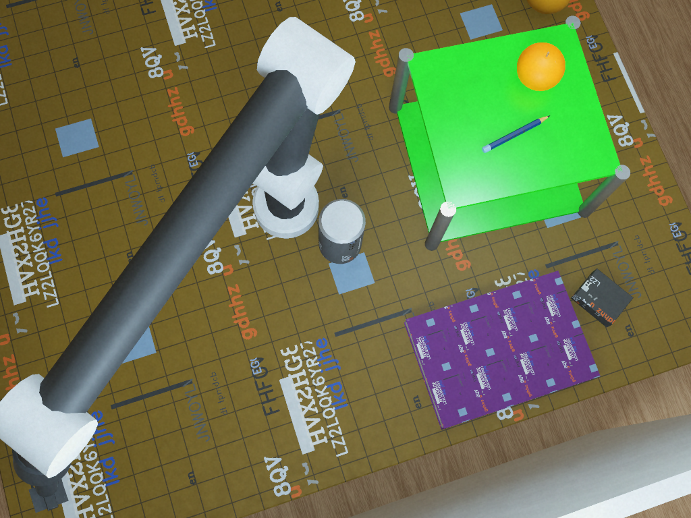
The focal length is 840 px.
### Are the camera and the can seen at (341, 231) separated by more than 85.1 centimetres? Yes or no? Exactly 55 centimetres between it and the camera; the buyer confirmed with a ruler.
No.

